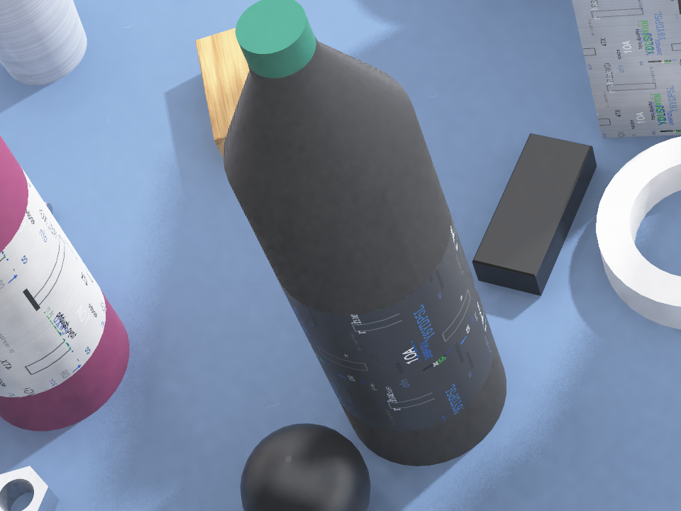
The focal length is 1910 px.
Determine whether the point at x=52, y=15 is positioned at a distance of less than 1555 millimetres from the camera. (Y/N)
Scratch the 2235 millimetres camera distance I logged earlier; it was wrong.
Y
